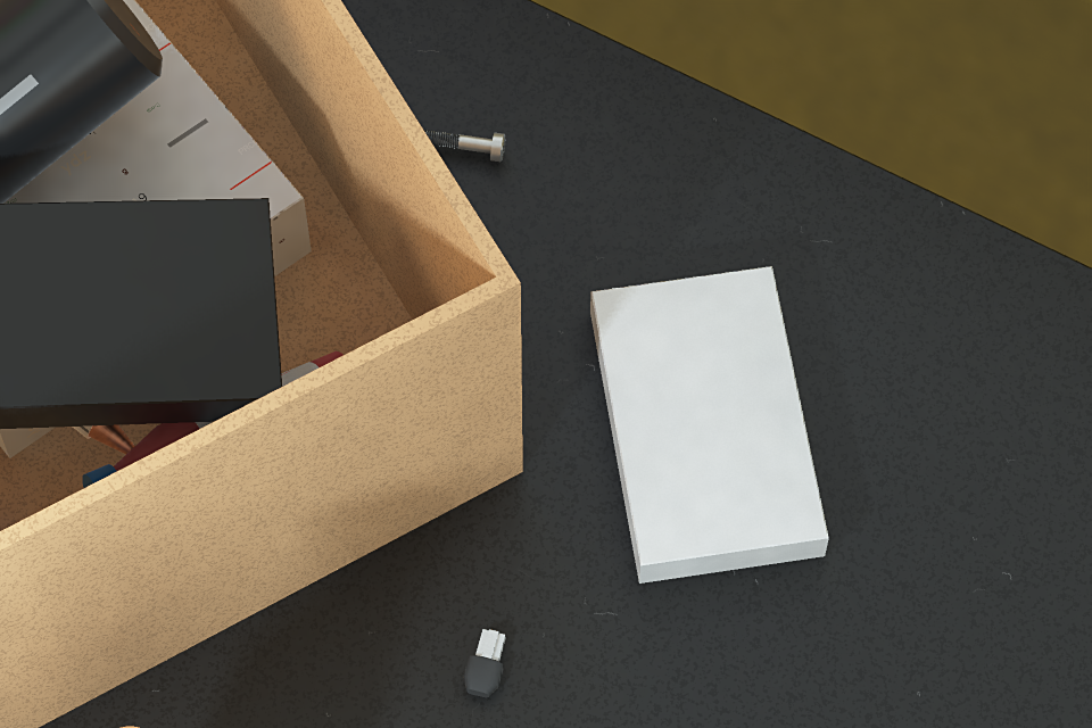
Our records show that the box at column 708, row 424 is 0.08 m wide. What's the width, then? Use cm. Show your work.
Physical size = 8.0 cm (your figure)
There's nothing to calculate: the width is 8.0 cm.
